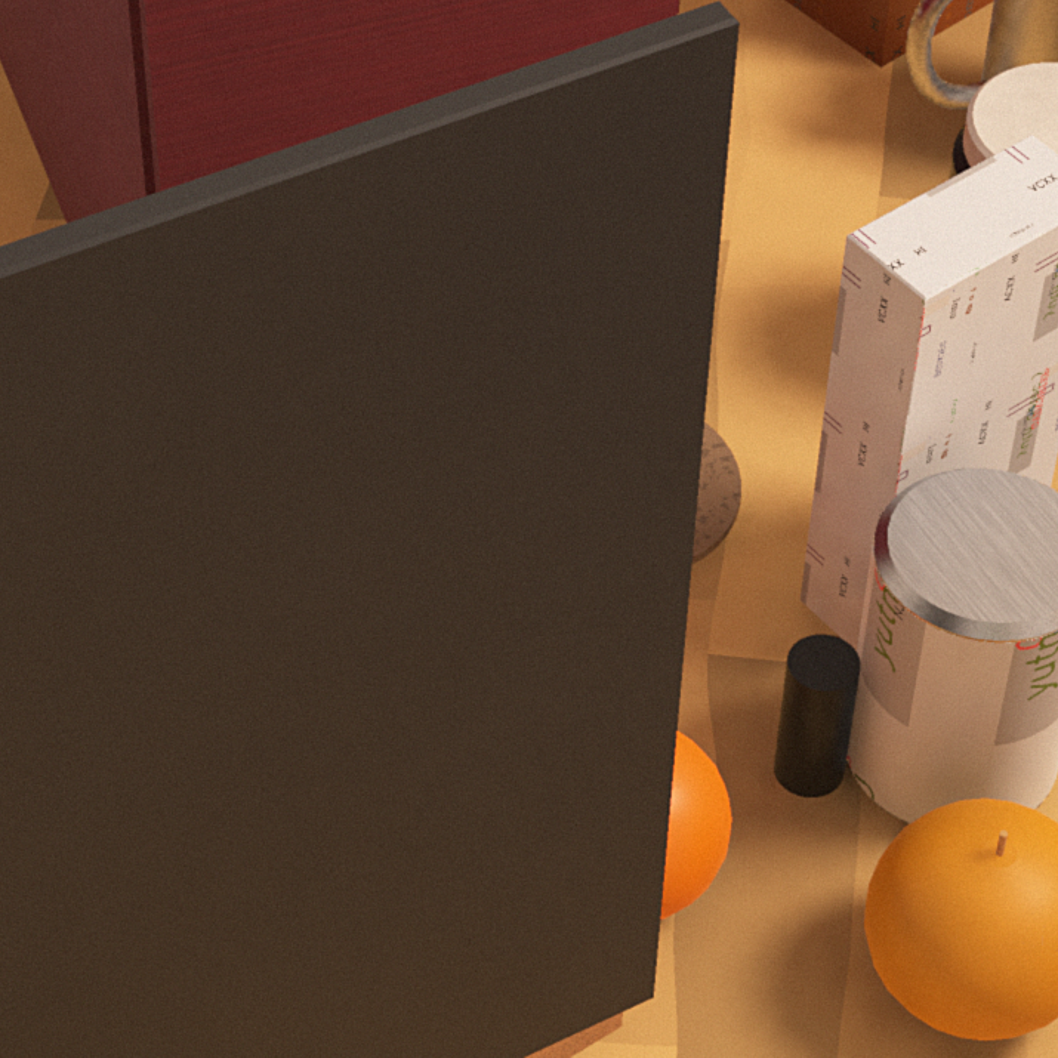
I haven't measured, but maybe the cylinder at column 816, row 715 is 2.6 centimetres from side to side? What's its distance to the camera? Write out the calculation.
Physical size ≈ 2.4 cm
Edges: (781, 710), (851, 721)
Size in pixels = sqrt((851 - 781)^2 + (721 - 710)^2) = 71 px
Focal length ≈ 3220 px
Depth = focal length * physical size / size in pixels = 3220 * 2.4 / 71 = 108.8 cm
